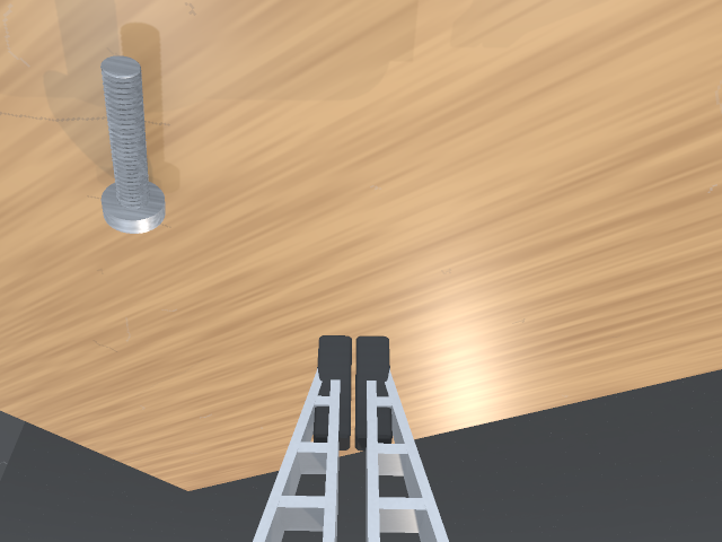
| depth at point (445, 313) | 9.4 inches |
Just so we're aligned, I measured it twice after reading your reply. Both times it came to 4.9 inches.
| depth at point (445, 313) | 4.9 inches |
